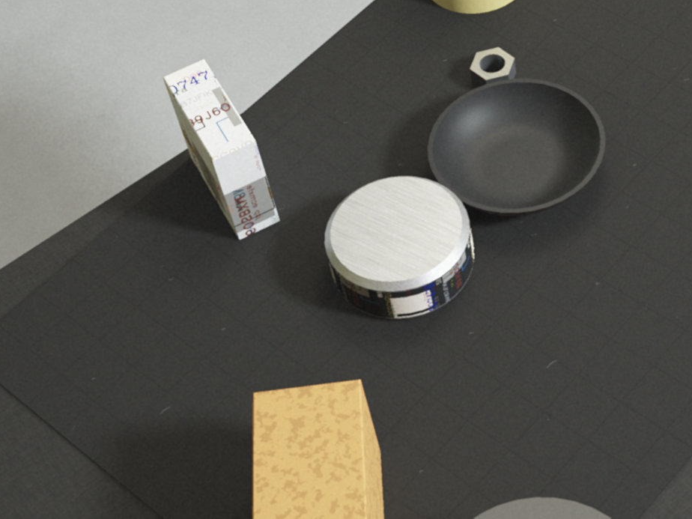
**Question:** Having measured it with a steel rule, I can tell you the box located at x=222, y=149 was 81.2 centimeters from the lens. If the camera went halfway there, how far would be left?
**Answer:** 40.6 centimeters

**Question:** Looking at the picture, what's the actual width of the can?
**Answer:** 7.3 centimeters

